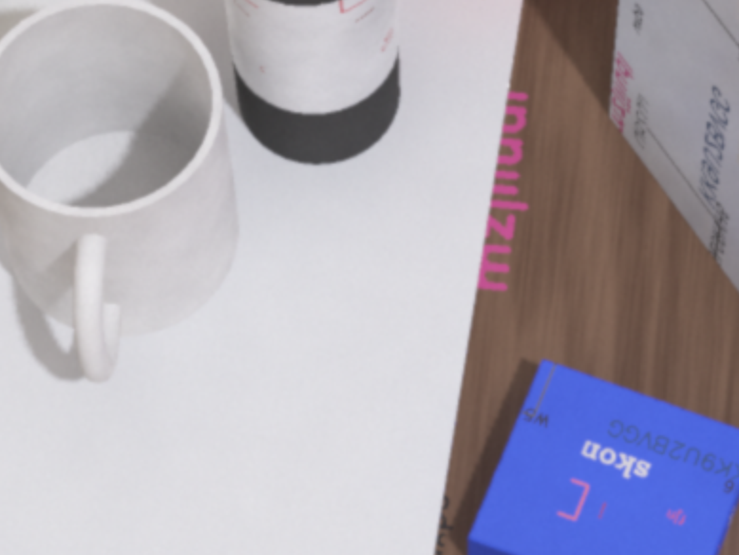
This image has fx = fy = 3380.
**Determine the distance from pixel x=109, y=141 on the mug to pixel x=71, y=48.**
6.7 cm

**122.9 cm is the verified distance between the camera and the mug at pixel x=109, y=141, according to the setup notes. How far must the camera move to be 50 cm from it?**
72.9 cm

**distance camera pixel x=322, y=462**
117.7 cm

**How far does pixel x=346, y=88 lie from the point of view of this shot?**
118 cm

